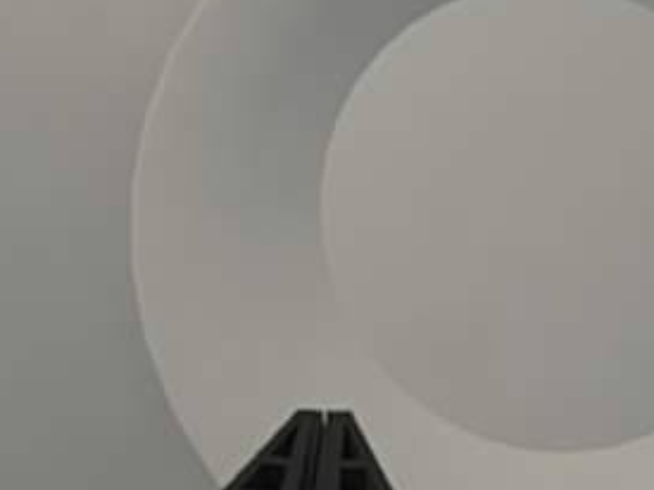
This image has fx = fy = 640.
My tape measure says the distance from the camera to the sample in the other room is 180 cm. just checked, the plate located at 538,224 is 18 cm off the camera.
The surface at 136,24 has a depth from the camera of 22 cm.
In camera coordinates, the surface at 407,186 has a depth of 19 cm.
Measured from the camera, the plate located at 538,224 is 18 cm away.
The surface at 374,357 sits 18 cm from the camera.
